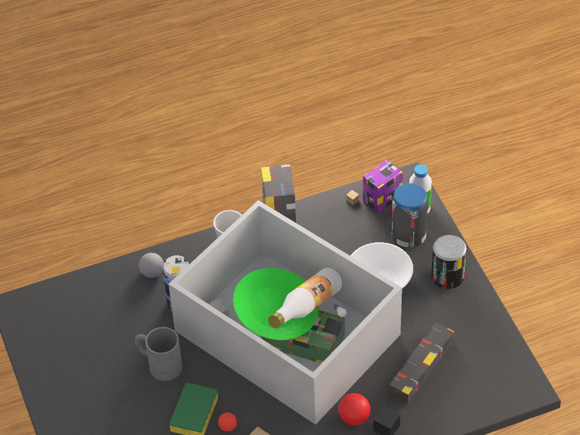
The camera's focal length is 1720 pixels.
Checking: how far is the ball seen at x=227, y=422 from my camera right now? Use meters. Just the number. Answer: 3.61
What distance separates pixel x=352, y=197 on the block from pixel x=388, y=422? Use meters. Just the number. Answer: 0.64
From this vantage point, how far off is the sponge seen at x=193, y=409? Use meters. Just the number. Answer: 3.64
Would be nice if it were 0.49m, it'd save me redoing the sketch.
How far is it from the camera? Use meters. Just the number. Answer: 3.64
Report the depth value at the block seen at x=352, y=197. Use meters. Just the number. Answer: 4.02
